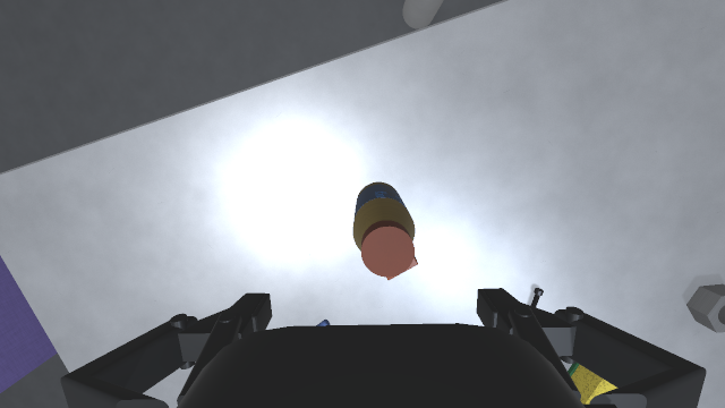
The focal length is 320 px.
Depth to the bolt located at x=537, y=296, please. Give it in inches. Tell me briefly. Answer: 12.4 inches, roughly.
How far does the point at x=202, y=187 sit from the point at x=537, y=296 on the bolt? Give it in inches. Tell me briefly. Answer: 13.4 inches or so.
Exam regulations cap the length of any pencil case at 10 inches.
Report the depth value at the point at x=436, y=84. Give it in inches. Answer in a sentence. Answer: The camera is 11 inches from the point at x=436, y=84.
